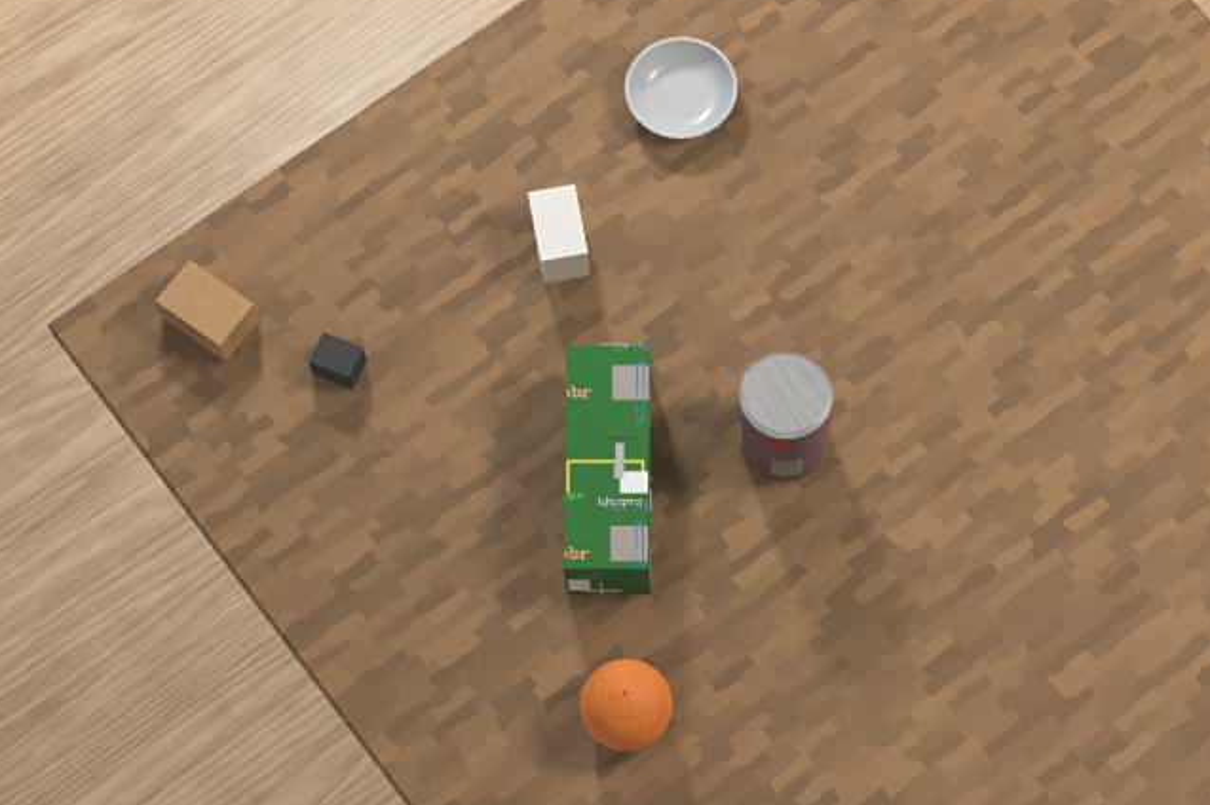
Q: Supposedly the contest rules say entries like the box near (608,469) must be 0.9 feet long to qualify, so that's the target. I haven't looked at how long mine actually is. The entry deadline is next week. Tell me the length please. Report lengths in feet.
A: 0.7
